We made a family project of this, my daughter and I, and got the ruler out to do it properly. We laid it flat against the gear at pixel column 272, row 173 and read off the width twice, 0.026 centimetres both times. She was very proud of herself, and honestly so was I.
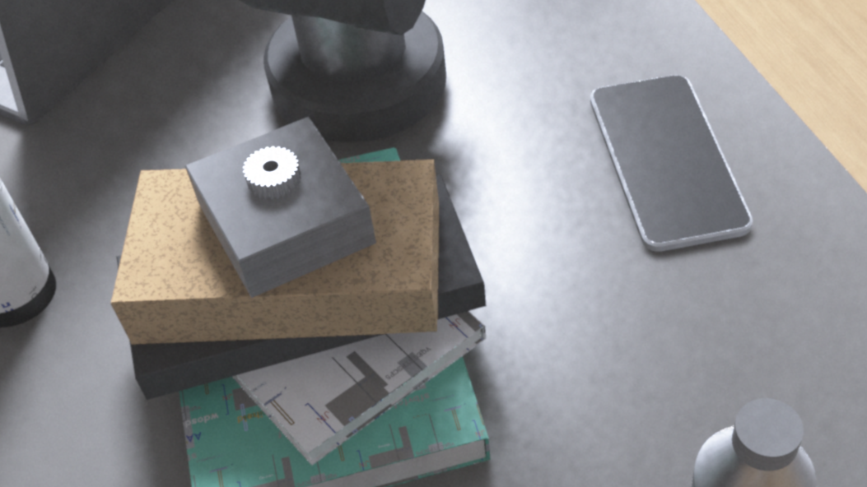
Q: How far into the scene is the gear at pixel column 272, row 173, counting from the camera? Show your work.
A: 0.026 centimetres can't be right, so I'll go by the picture.
Physical size ≈ 2.8 cm
Edge pixels: (246, 180), (298, 165)
Size in the image = sqrt((298 - 246)^2 + (180 - 165)^2) = 54 px
Focal length ≈ 1150 px
Distance = focal length * physical size / size in the image = 1150 * 2.8 / 54 = 59.6 cm
